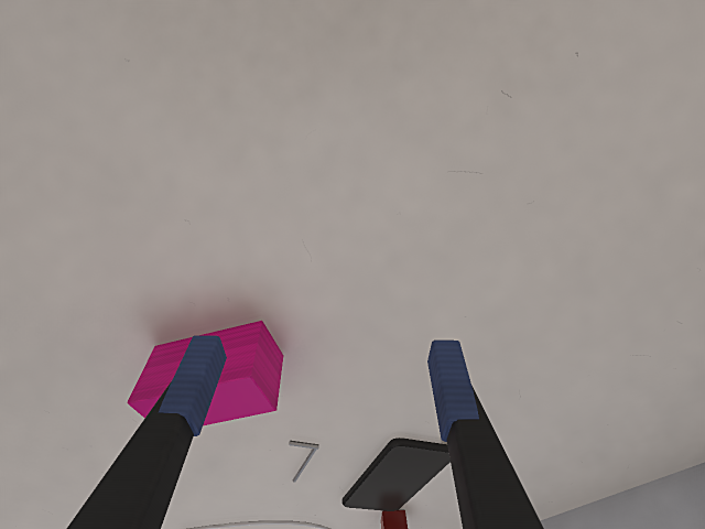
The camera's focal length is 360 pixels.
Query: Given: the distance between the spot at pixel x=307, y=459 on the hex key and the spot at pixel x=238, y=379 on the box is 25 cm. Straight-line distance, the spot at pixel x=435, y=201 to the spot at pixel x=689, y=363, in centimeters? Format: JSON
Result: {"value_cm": 35.9}
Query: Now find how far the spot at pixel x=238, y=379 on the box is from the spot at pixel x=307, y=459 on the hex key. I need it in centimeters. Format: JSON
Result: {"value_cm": 25}
